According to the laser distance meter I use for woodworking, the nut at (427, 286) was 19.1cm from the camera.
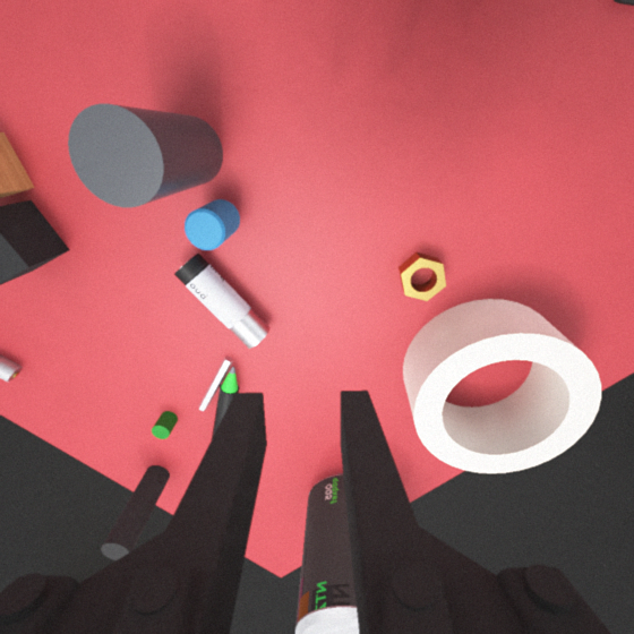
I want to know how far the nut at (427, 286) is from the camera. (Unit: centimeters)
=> 19.1 cm
